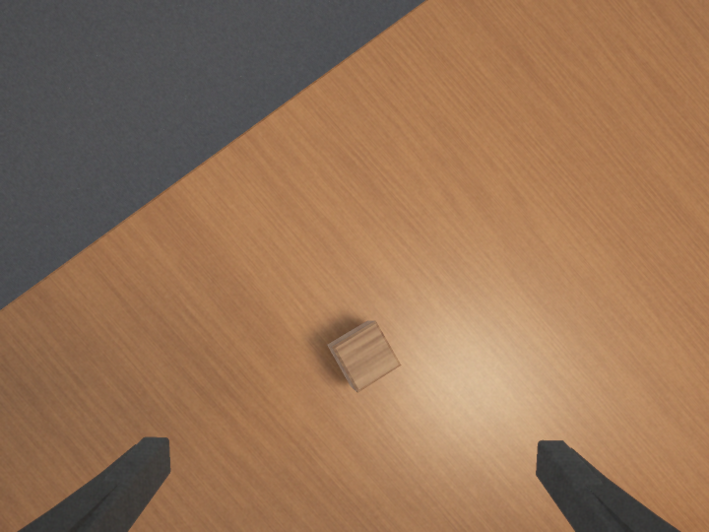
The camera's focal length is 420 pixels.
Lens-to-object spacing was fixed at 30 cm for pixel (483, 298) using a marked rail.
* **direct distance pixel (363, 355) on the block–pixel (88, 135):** 90 cm
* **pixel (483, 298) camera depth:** 30 cm
